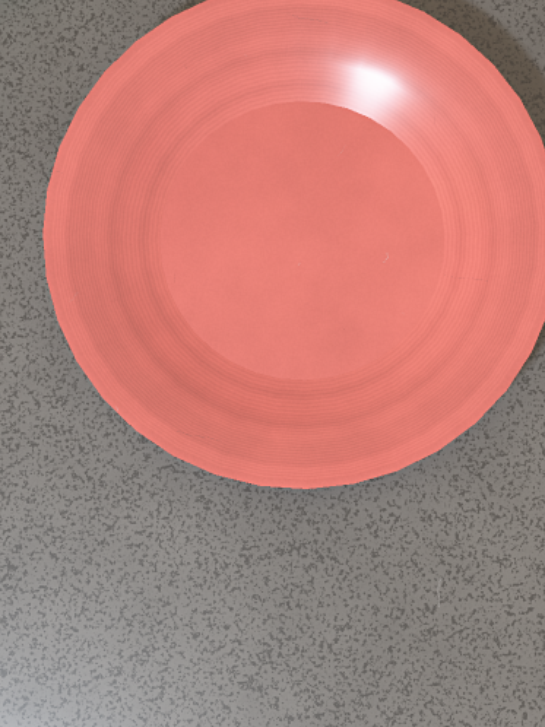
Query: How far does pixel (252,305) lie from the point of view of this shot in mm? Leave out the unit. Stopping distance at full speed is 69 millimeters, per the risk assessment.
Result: 586
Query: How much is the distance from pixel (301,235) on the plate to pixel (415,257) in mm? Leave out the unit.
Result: 43
